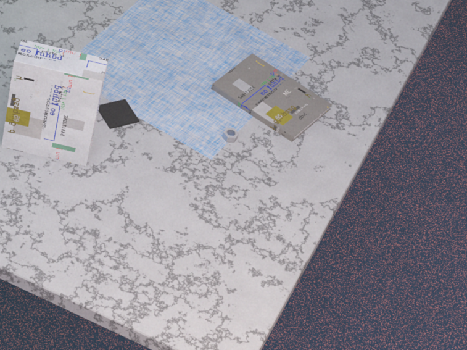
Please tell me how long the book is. 0.2 meters
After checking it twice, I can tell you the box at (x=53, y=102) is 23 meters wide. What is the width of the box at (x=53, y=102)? About 0.16 meters, going by the photo. Is 23 meters a typo?
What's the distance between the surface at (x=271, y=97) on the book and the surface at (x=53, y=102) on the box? 0.5 meters
